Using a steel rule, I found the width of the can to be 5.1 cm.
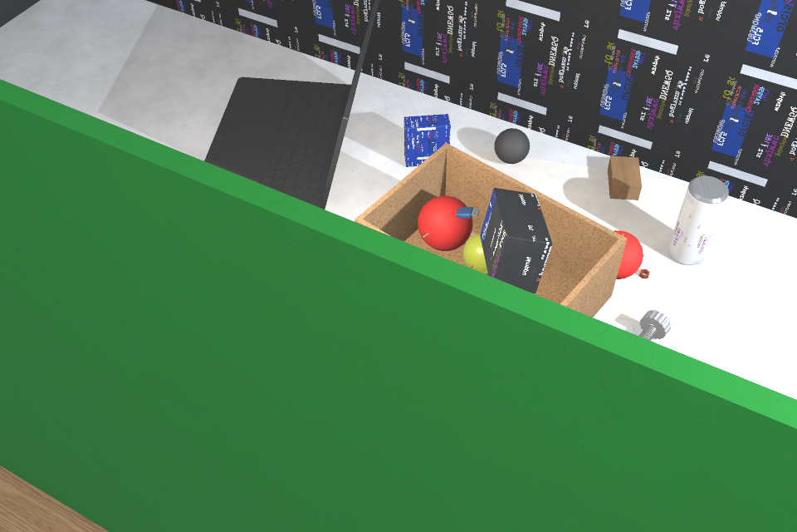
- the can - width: 5.1 cm
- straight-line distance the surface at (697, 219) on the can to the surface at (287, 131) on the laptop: 67.3 cm
